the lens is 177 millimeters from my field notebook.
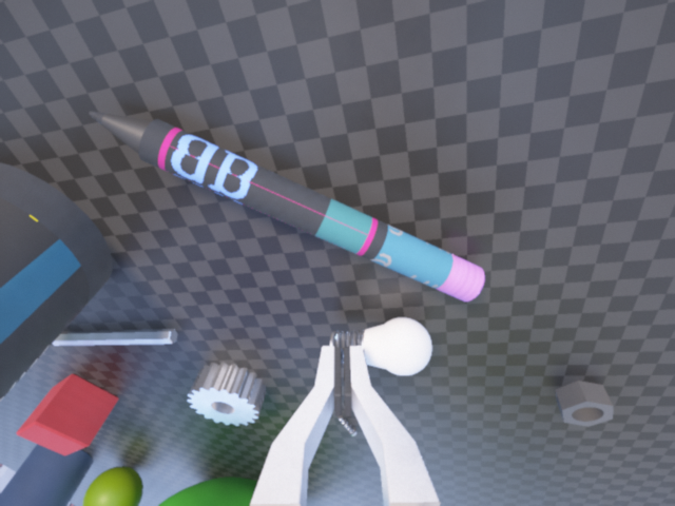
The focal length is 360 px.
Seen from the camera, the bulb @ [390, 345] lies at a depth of 137 millimeters.
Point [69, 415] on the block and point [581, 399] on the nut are 266 millimeters apart.
